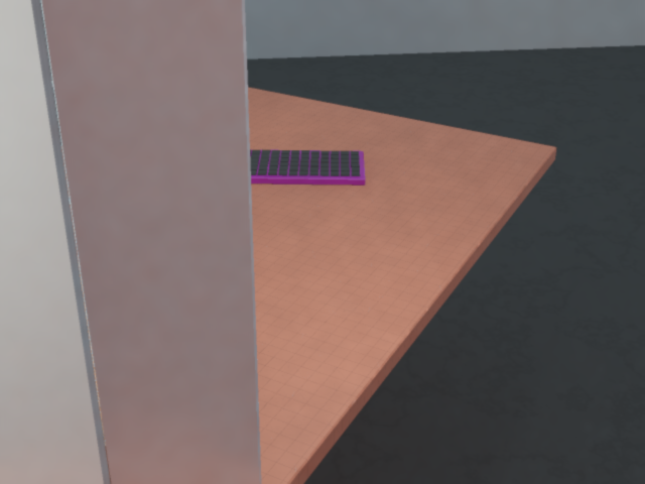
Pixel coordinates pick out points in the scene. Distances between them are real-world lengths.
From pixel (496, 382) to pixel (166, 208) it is 154.4 centimeters.
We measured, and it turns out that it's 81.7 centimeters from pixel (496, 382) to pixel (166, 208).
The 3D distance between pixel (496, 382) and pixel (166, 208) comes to 81.7 centimeters.
